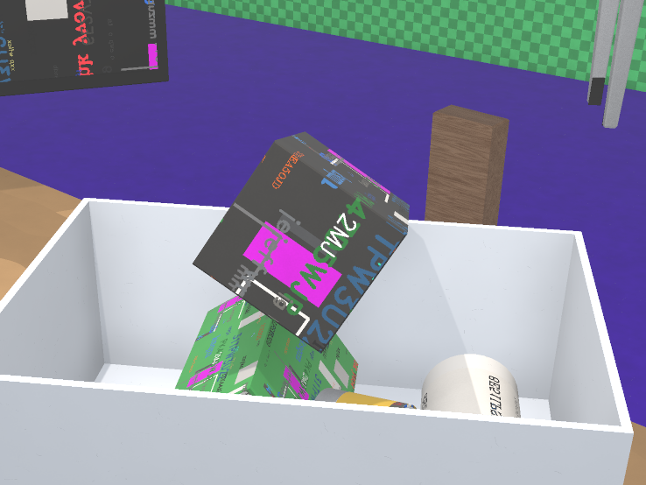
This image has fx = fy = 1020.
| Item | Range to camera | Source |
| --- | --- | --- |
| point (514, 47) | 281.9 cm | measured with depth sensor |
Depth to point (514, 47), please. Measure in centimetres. 281.9 cm
